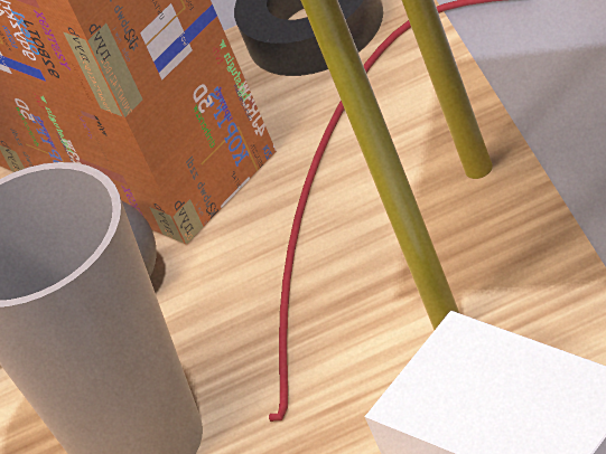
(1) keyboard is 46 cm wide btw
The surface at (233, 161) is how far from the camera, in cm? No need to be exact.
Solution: ~98 cm.
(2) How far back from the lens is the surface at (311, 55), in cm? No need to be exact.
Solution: ~102 cm.
